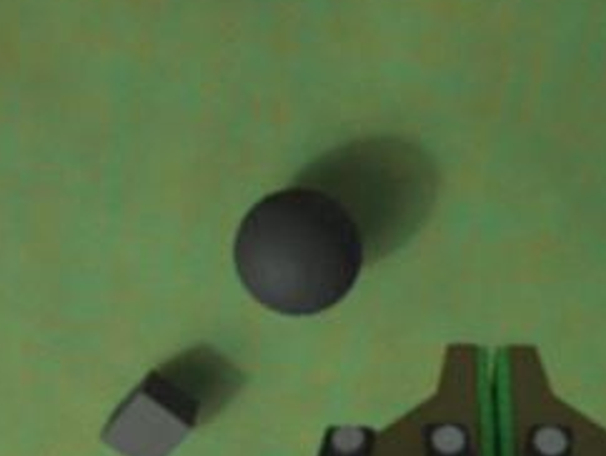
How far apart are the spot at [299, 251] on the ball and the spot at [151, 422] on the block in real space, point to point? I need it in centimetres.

8.4 cm

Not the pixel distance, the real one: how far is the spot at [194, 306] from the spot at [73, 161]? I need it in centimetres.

6.3 cm

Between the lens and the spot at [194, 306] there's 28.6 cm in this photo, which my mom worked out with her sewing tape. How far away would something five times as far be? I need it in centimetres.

143 cm

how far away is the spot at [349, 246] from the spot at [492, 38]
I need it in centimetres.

9.2 cm

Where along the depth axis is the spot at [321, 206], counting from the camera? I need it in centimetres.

24.7 cm

